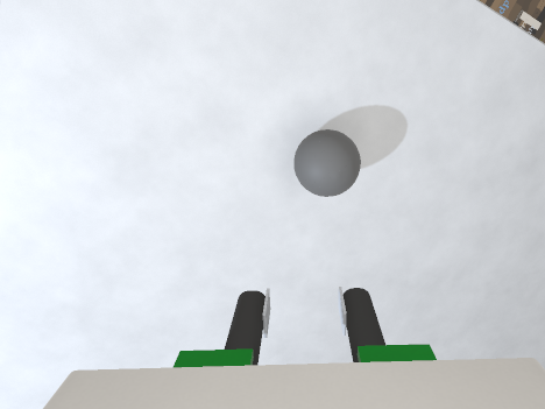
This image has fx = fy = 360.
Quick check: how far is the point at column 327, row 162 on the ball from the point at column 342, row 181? 24 mm
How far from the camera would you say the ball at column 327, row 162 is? 323 mm
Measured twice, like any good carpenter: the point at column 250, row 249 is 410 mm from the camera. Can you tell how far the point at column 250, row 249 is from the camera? 410 mm
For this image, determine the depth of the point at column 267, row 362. 494 mm
